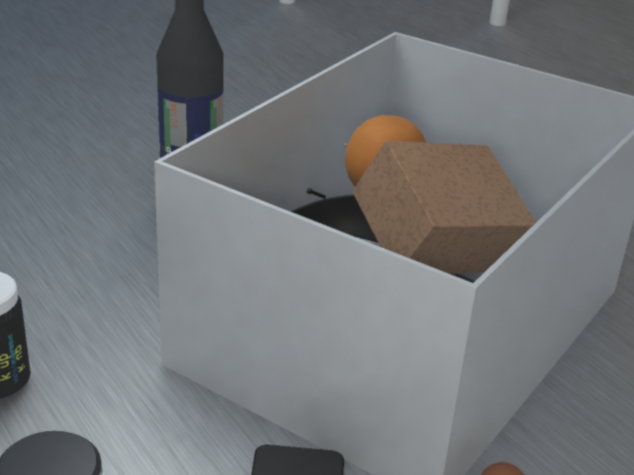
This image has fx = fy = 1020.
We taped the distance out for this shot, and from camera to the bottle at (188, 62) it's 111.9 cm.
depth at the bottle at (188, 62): 111.9 cm
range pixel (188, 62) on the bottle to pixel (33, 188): 27.9 cm
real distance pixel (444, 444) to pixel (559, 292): 20.4 cm
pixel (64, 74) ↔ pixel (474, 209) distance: 89.3 cm
